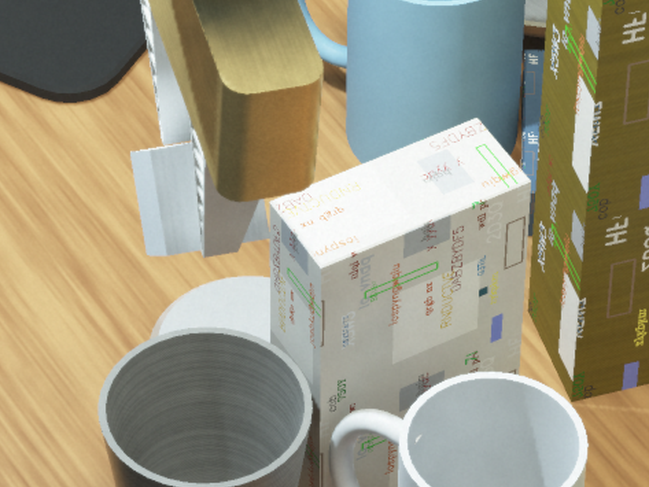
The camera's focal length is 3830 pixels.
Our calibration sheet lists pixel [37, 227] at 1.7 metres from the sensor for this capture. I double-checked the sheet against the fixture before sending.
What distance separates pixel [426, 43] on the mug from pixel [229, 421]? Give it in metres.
approx. 0.204m
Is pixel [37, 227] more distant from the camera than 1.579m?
yes
